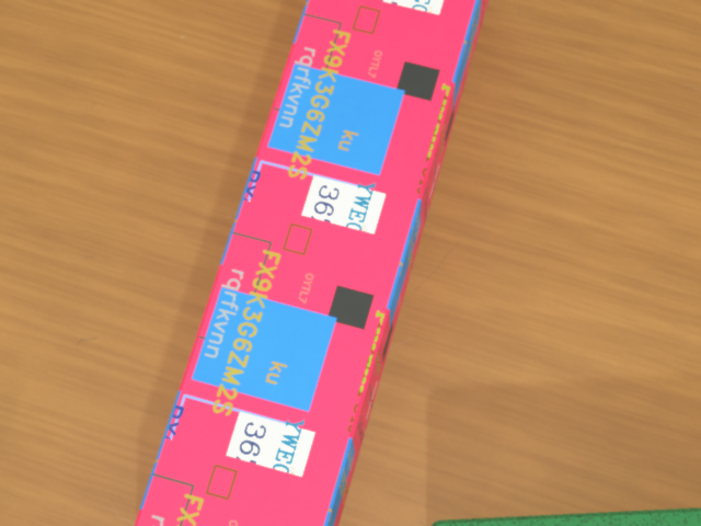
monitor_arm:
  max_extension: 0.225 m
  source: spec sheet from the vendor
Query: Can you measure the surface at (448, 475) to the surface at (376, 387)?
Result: Roughly 0.03 m.
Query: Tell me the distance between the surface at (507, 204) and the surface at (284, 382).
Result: Looks like 0.091 m.
